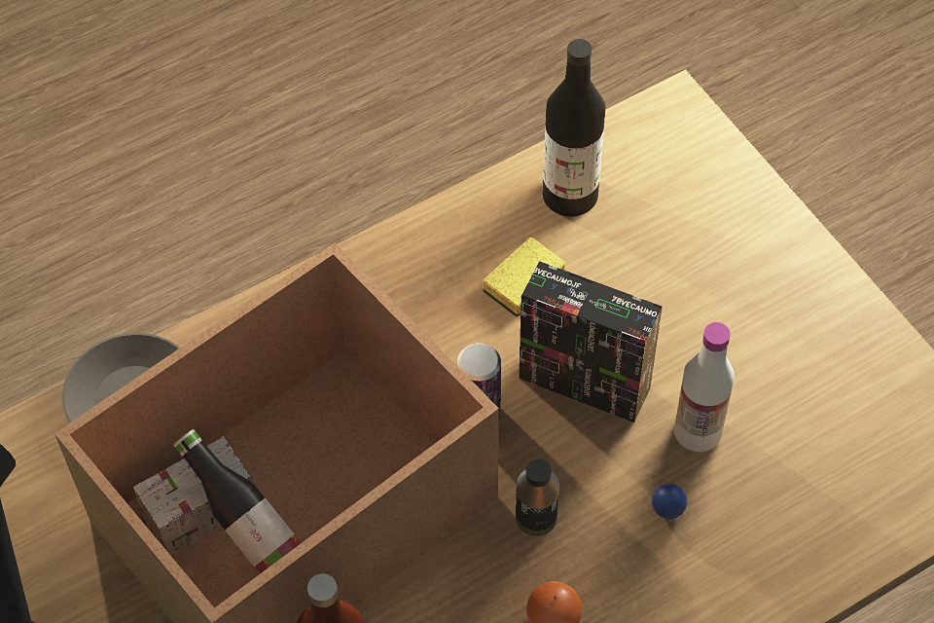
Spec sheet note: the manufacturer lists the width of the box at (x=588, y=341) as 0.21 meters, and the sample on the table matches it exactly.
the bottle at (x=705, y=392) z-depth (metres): 2.67
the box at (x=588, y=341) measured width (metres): 0.21
